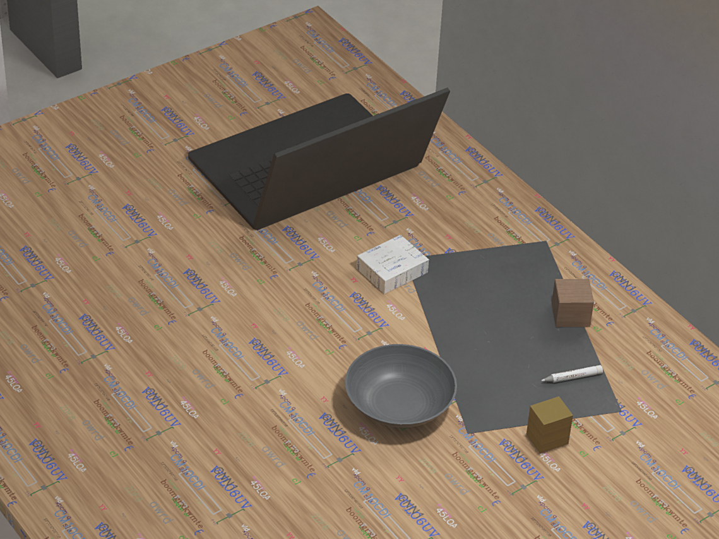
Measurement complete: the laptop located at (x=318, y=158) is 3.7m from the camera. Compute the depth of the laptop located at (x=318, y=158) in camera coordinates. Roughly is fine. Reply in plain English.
Along the camera's viewing axis, the laptop located at (x=318, y=158) is 3.7m out.
